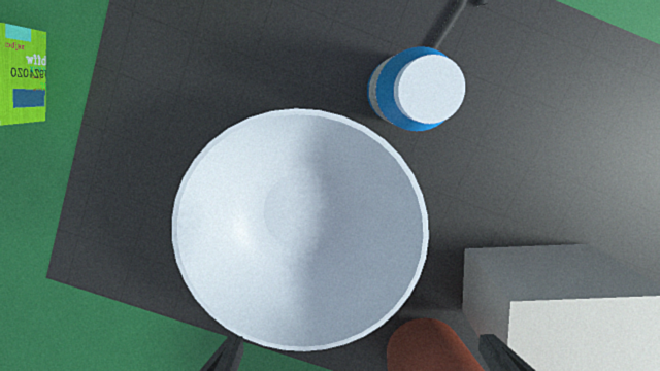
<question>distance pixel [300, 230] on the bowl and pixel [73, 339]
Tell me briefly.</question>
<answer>Roughly 0.198 m in a straight line.</answer>
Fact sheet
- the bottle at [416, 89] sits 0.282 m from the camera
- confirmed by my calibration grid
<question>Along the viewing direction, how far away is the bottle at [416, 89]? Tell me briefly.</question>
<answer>From what you told me, 0.282 m.</answer>
